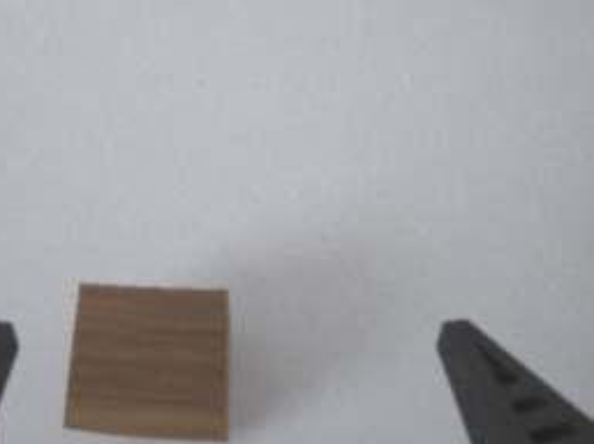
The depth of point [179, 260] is 0.162 meters.
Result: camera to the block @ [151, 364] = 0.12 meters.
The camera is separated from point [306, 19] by 0.215 meters.
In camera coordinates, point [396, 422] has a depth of 0.154 meters.
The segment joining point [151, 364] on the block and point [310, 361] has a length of 0.055 meters.
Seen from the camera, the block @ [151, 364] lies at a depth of 0.12 meters.
